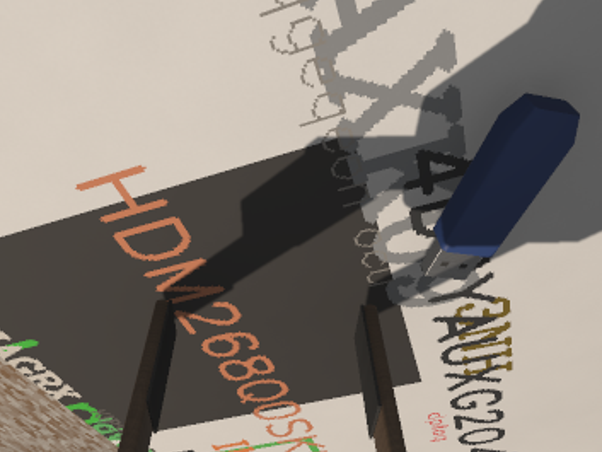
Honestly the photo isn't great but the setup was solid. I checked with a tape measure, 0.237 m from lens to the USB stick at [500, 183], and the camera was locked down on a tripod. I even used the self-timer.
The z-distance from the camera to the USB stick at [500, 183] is 0.237 m.
